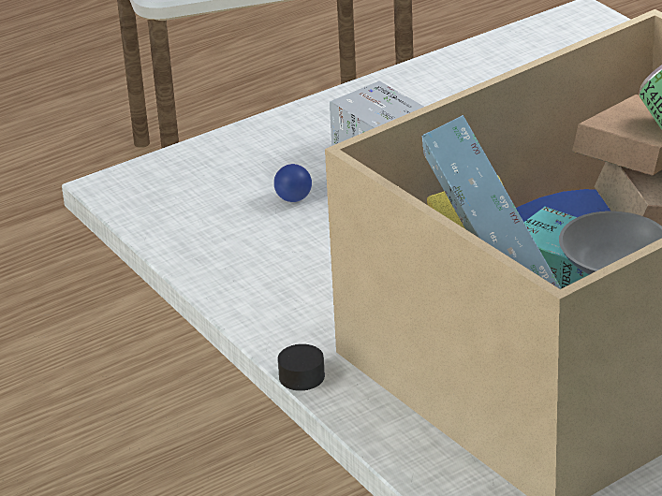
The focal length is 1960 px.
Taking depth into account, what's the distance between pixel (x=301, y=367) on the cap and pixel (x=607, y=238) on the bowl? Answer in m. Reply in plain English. Close to 0.3 metres.
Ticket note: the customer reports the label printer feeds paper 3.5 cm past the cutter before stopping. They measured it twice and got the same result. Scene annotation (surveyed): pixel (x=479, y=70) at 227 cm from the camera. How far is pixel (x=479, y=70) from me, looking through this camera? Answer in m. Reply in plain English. Using the given value, 2.27 metres.
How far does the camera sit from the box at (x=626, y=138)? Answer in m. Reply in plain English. 1.7 metres.
